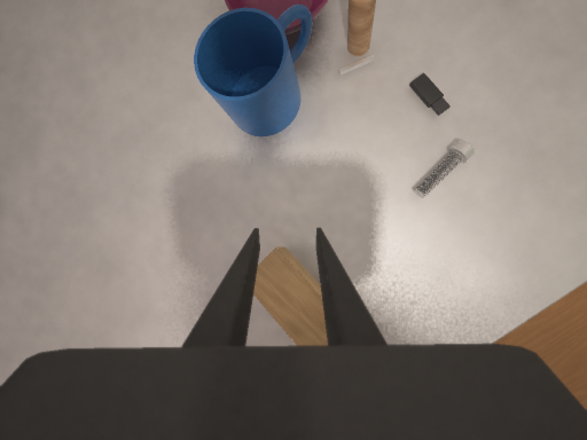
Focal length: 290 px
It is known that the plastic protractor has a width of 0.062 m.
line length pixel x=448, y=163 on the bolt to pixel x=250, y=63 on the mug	0.218 m.
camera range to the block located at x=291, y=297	0.245 m.
